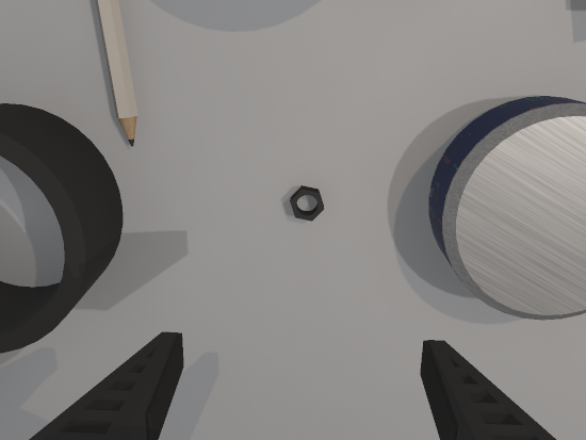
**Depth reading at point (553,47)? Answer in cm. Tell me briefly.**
About 23.9 centimeters from the camera.

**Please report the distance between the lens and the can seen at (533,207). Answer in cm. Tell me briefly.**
Maybe 22.2 centimeters.

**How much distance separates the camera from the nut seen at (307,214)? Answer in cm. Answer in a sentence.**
That's 25.5 centimeters.

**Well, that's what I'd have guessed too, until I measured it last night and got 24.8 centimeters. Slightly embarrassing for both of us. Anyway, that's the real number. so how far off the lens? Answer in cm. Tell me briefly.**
According to the information above, 24.8 centimeters.

